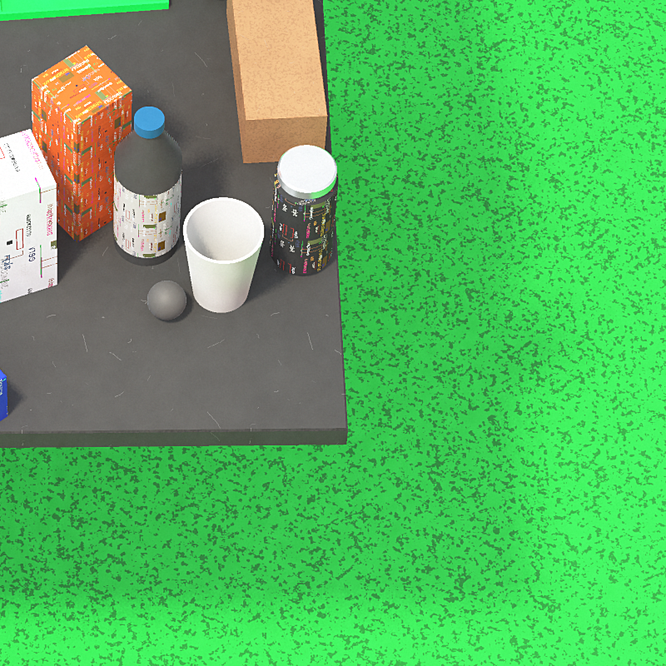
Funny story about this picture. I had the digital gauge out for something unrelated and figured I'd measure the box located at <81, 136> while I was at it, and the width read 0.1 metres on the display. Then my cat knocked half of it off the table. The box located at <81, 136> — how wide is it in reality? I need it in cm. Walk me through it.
Actual size ≈ 10.0 cm (your figure)
There's nothing to calculate: the width is 10.0 cm.
